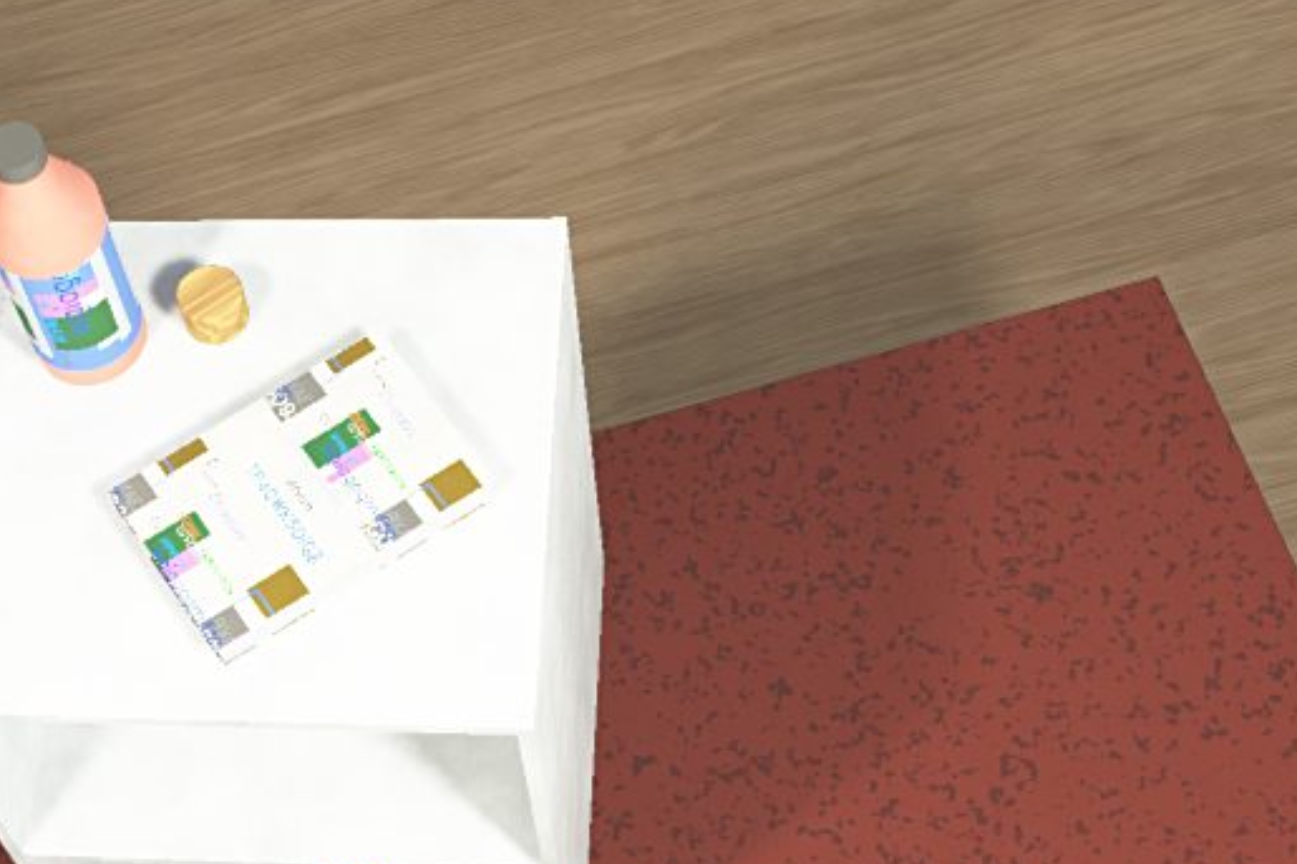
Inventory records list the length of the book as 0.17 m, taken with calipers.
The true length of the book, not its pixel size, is 0.17 m.
